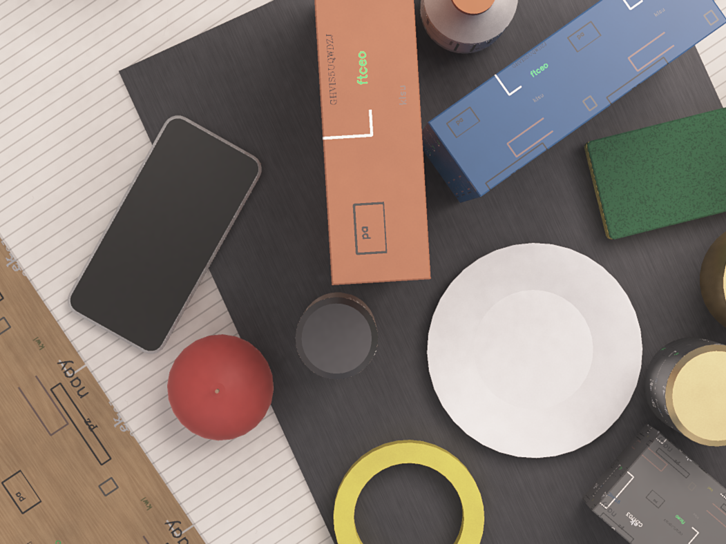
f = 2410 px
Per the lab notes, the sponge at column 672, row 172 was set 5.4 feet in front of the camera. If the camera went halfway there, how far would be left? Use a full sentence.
Going by the figure you gave, it's 2.7 feet.

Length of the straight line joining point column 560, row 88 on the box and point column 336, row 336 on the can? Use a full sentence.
Measured in 3D, the distance from point column 560, row 88 on the box to point column 336, row 336 on the can is 0.8 feet.

